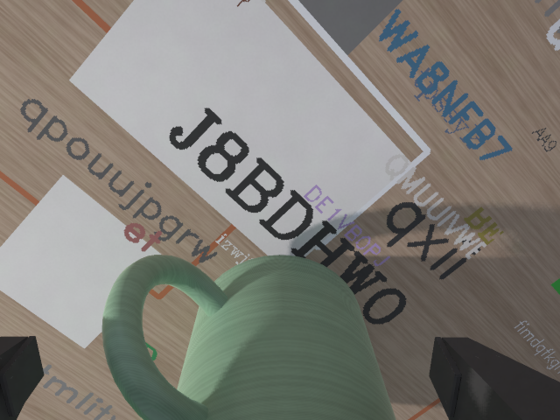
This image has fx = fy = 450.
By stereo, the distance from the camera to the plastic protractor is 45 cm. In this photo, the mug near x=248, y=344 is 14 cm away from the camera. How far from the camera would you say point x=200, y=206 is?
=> 18.5 cm
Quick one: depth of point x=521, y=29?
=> 16.2 cm
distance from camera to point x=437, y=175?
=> 18.2 cm
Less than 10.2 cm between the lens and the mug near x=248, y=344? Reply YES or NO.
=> NO
